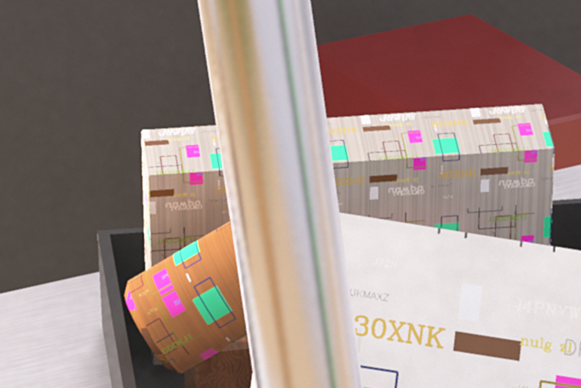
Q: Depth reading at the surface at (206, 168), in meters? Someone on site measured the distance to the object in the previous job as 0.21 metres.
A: 2.76 metres.
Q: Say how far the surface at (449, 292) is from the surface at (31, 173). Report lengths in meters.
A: 1.85 metres.
